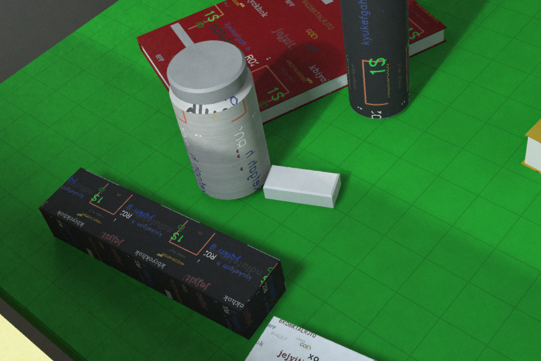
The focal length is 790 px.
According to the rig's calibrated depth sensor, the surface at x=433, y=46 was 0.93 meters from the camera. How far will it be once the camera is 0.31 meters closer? Going by the figure you gave, it's 0.62 meters.
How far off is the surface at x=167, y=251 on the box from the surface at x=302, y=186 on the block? 0.154 meters
